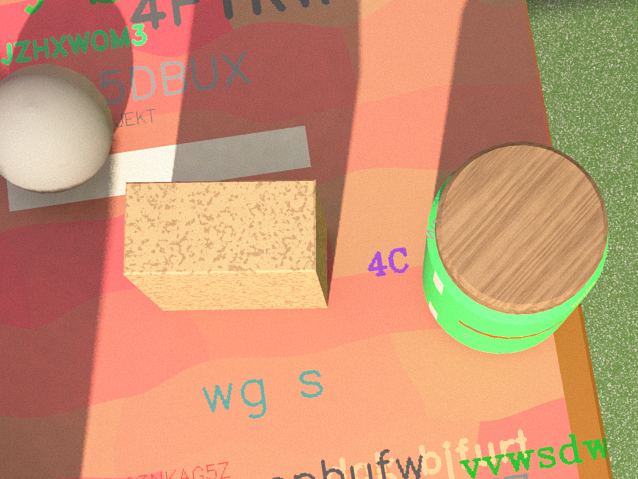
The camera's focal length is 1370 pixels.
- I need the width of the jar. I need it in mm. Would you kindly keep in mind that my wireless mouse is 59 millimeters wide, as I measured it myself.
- about 68 millimeters
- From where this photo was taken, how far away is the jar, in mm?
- about 503 millimeters
